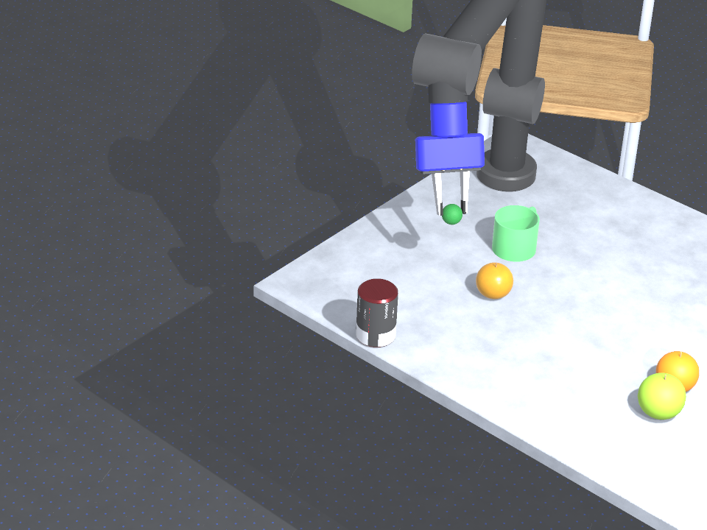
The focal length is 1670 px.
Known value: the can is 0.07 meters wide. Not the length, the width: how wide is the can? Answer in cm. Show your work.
Actual span = 7.0 cm (given)
No estimate is needed, so the answer is 7.0 cm.
